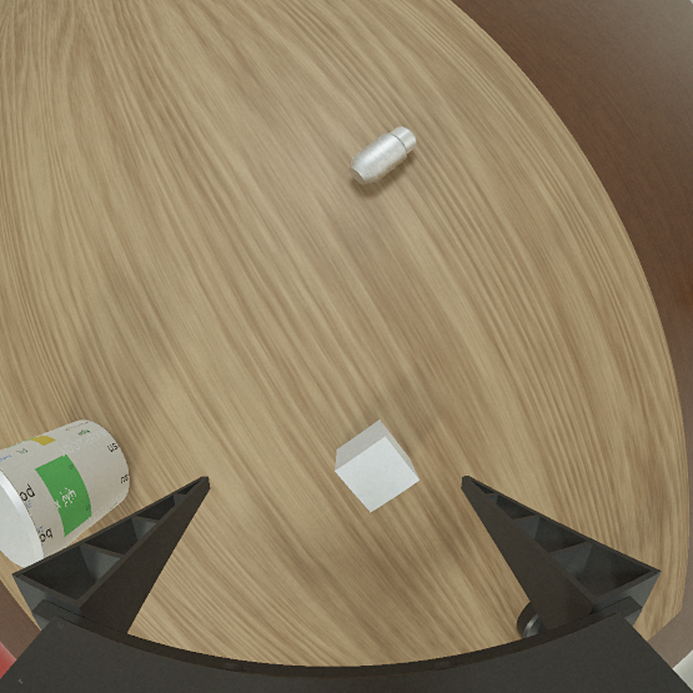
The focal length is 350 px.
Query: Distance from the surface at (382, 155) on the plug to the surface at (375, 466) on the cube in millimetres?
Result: around 178 millimeters
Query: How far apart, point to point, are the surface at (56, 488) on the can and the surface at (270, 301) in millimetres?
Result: around 178 millimeters
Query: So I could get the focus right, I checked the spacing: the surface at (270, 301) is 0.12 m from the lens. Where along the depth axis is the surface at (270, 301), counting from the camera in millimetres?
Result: 120 millimeters
